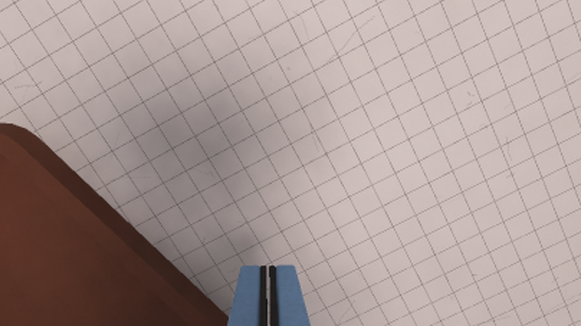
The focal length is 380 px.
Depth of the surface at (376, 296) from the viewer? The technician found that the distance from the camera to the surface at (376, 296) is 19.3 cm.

19.3 cm

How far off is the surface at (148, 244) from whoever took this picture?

17.1 cm

